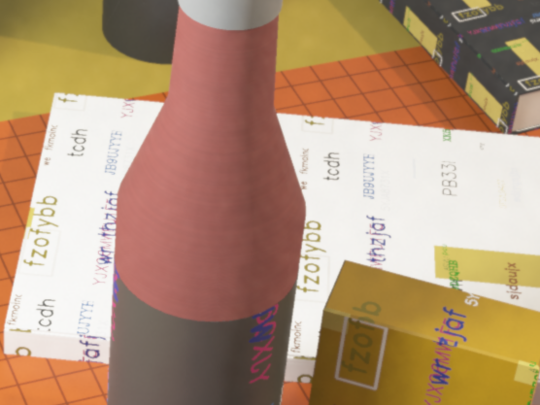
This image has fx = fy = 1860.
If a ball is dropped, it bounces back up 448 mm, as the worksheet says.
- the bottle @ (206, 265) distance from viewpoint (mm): 563
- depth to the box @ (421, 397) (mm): 638
